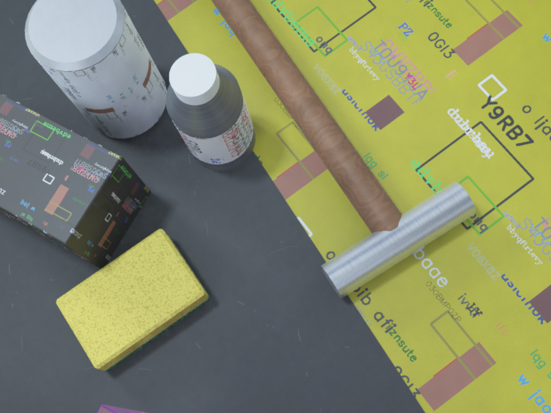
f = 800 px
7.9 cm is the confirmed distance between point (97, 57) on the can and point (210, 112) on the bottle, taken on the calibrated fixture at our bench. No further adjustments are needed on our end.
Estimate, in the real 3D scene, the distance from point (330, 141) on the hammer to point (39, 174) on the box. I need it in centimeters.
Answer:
20.2 cm
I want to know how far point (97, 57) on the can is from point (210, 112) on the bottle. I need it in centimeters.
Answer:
7.9 cm
